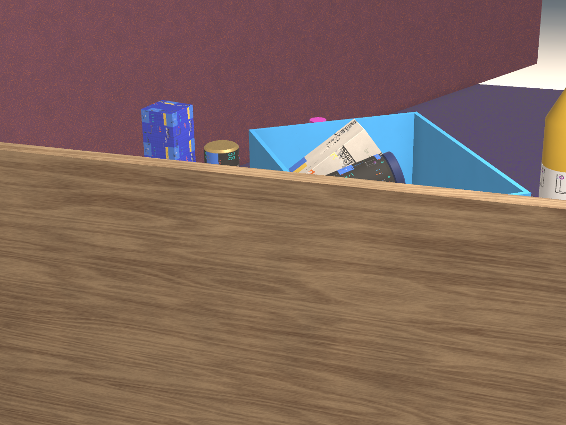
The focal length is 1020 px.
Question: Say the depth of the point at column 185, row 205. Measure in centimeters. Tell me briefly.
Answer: Its depth is about 93.9cm.

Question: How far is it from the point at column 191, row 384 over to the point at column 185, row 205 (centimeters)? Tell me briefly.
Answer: 19.2cm

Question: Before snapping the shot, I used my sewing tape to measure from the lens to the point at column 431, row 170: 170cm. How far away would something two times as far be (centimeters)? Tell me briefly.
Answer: It works out to 340cm.

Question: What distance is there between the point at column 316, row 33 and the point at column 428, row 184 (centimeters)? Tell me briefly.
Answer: 329.3cm

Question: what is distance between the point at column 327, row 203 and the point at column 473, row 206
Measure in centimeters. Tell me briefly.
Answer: It comes to 12.5cm.

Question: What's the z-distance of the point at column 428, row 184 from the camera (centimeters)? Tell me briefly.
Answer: The depth is 171.7cm.

